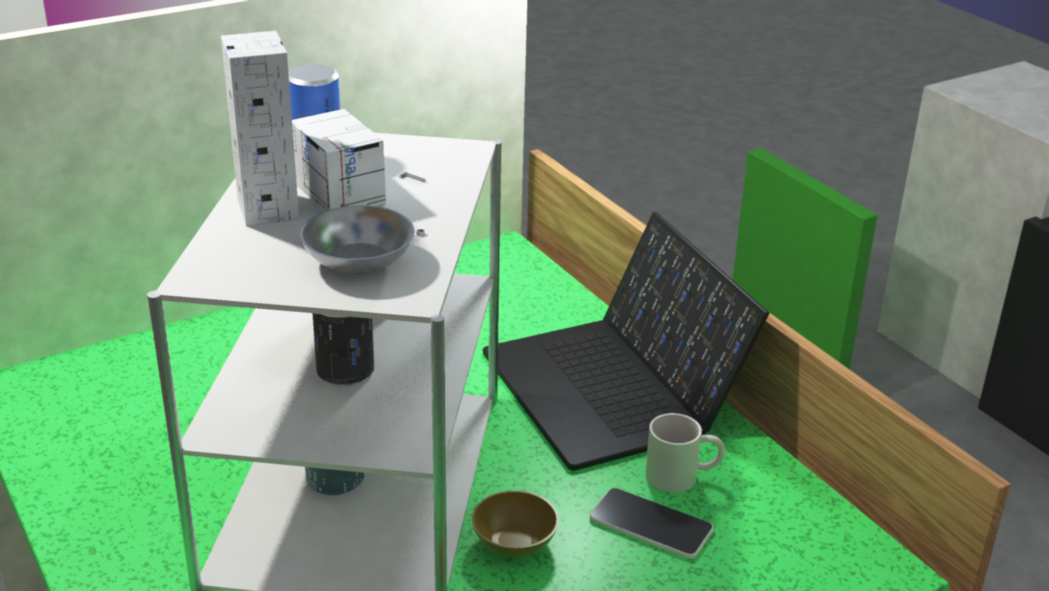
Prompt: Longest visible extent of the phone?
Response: 0.16 metres

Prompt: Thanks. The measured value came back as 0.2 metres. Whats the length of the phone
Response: 0.2 metres

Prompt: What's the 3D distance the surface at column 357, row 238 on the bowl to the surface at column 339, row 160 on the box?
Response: 0.13 metres

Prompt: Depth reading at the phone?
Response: 2.3 metres

